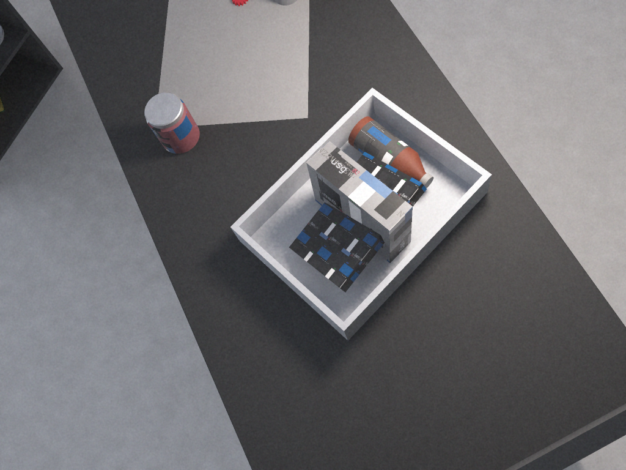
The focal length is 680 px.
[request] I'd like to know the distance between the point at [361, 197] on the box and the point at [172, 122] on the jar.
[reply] Around 17.1 inches.
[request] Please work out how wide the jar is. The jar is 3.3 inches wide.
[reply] 3.3 inches.
